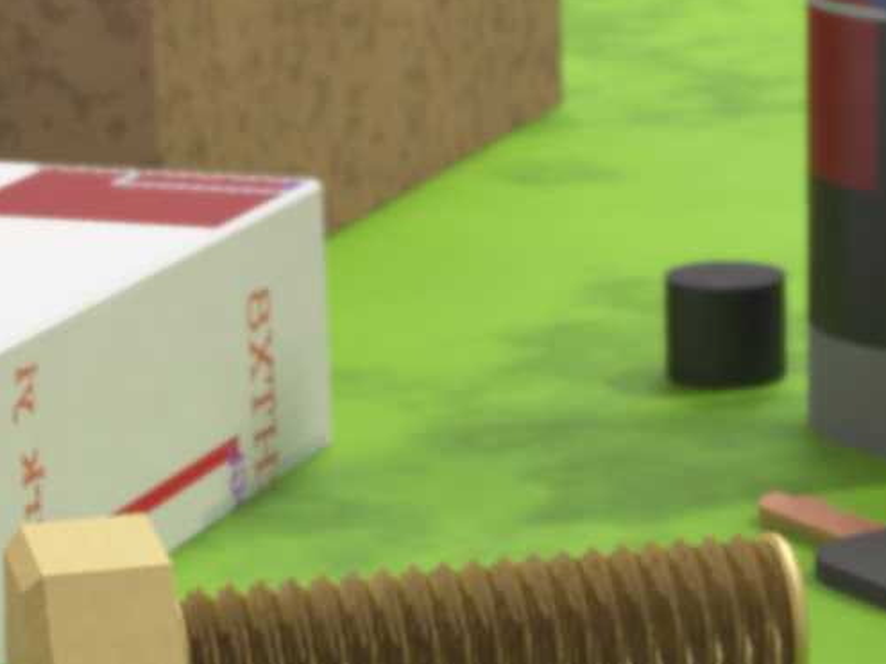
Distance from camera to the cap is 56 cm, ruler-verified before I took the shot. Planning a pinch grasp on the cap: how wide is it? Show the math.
Depth ≈ 56.0 cm (your figure)
Edge pixels: (664, 324), (786, 324)
Size in pixels = 786 − 664 = 122 px
Focal length ≈ 3870 px
Physical size = depth × size in pixels / focal length = 56.0 × 122 / 3870 = 1.8 cm
